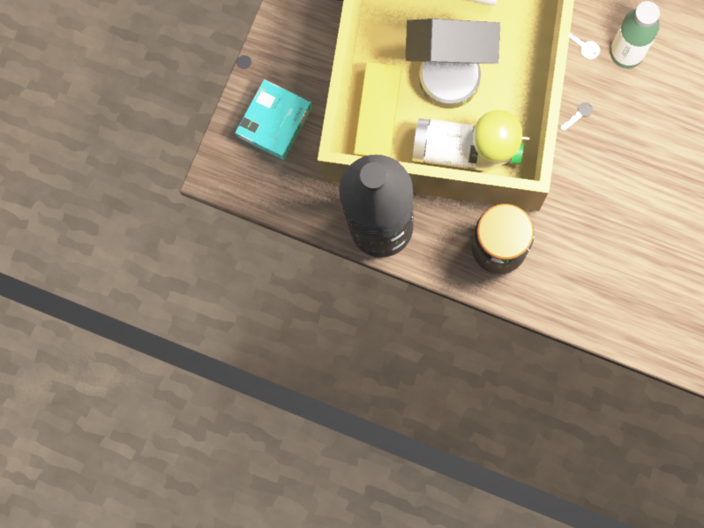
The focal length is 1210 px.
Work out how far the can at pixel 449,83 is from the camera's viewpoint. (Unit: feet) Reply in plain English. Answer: Measured from the camera, the can at pixel 449,83 is 5.4 feet away.
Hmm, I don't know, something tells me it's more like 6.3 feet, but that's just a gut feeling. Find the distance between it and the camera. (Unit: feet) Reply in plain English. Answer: The can at pixel 449,83 has a depth from the camera of 5.4 feet.
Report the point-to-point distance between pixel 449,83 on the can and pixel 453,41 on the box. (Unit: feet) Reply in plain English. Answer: The segment joining pixel 449,83 on the can and pixel 453,41 on the box has a length of 0.4 feet.
